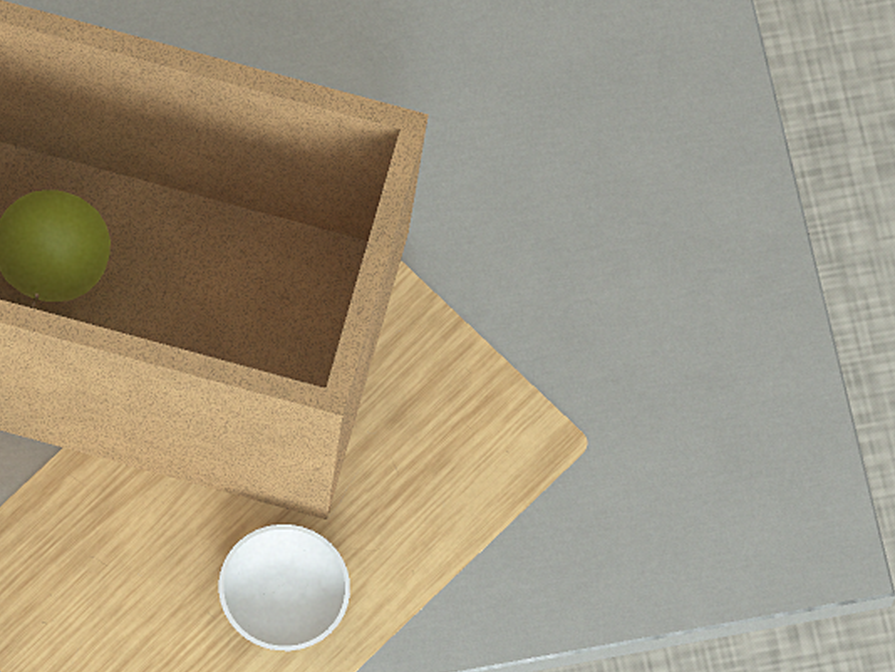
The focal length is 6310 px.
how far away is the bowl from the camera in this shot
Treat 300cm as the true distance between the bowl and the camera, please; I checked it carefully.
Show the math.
Depth = 300.0 cm (as stated)
No estimate is needed, so the answer is 300.0 cm.
